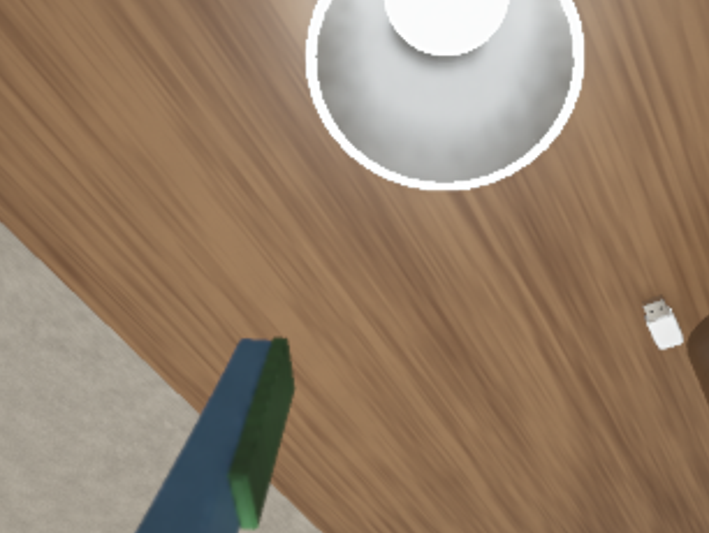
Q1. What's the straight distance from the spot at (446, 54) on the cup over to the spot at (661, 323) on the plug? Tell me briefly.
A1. Around 200 millimetres, point to point.

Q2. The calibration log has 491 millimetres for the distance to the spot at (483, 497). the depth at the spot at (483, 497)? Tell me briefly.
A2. The answer is 491 millimetres.

